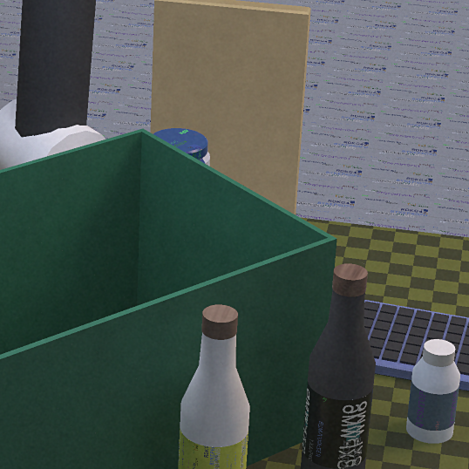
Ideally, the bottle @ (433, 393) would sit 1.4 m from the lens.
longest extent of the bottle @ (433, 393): 0.1 m
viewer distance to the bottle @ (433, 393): 1.68 m
